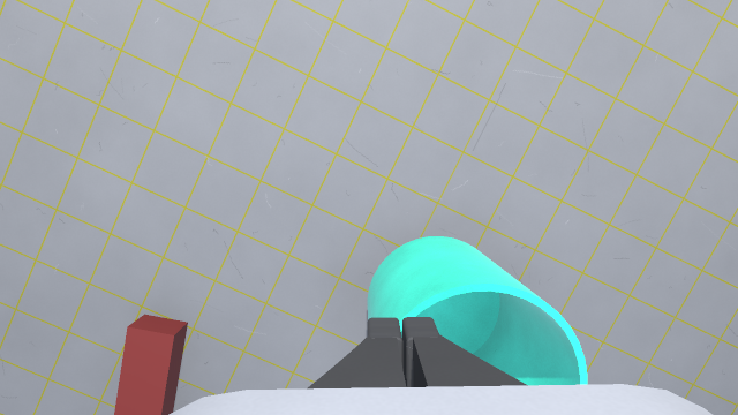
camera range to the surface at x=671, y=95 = 10 inches
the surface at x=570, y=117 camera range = 10 inches
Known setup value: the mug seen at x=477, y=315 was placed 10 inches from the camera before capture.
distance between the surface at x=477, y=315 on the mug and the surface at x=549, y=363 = 3 inches
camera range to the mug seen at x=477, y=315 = 10 inches
